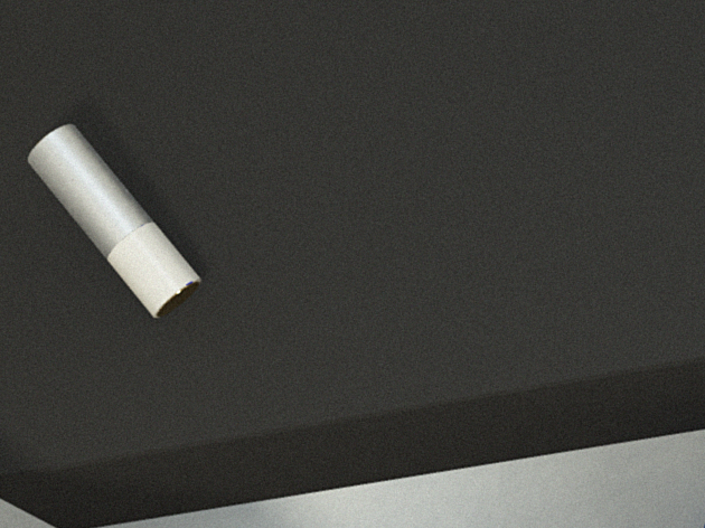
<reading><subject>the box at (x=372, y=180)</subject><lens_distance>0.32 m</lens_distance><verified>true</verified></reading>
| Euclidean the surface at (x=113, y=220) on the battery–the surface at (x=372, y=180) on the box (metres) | 0.05 |
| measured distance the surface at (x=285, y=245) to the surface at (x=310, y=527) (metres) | 0.07 |
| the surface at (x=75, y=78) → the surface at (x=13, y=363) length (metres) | 0.06 |
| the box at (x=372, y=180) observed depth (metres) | 0.32 |
